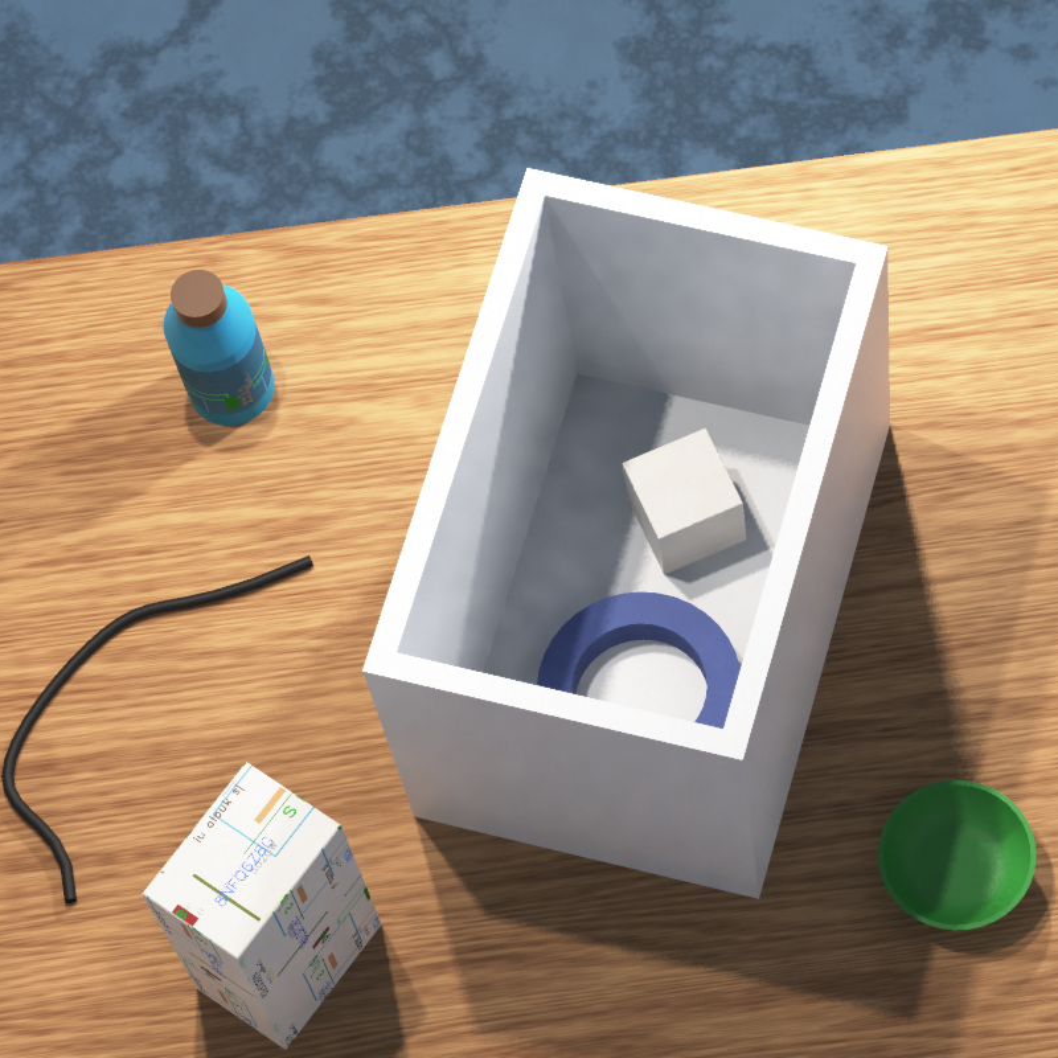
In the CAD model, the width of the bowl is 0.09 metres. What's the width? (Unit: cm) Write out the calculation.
Real size = 9.0 cm (from the question)
There's nothing to calculate: the width is 9.0 cm.
